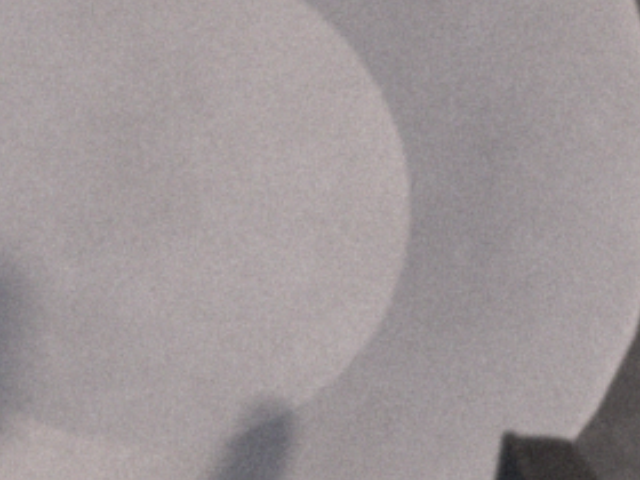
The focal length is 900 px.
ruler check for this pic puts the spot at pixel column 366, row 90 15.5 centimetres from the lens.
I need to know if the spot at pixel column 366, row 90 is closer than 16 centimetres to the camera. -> yes
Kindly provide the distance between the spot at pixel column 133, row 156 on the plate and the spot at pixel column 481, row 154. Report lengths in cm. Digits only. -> 5.9
